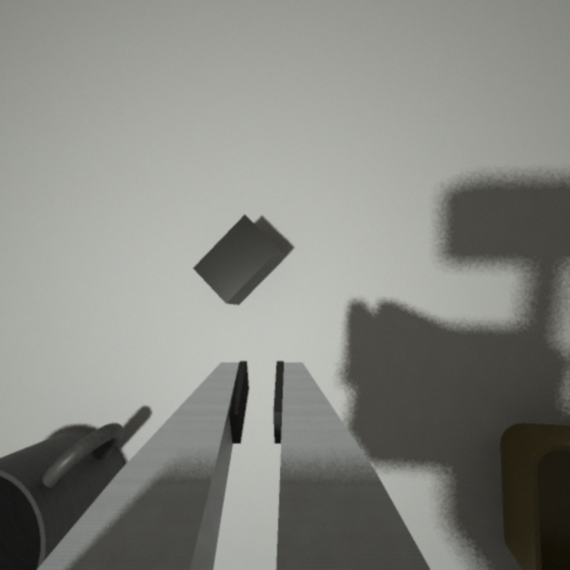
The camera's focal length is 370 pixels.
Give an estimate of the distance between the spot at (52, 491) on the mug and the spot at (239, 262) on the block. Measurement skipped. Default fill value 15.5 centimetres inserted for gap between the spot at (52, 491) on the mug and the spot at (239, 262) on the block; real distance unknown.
Approximately 17.7 centimetres.
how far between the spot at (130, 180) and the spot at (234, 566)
About 30.1 centimetres, straight-line.
